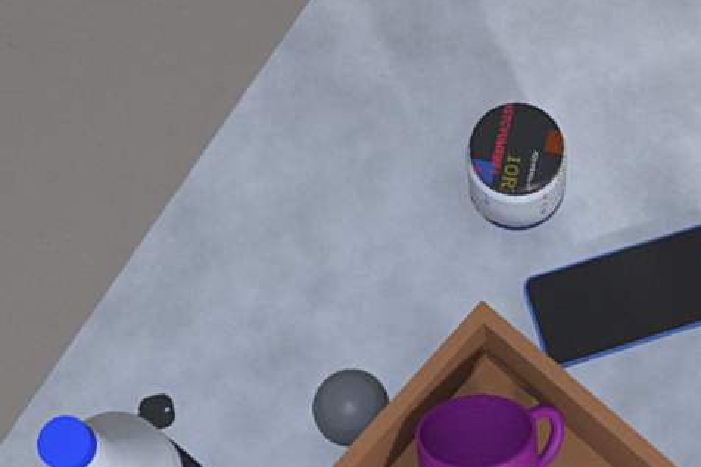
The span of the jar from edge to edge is 0.071 m.
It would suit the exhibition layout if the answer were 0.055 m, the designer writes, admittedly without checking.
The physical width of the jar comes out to 0.071 m.
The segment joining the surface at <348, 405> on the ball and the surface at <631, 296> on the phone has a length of 0.232 m.
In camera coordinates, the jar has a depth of 1.192 m.
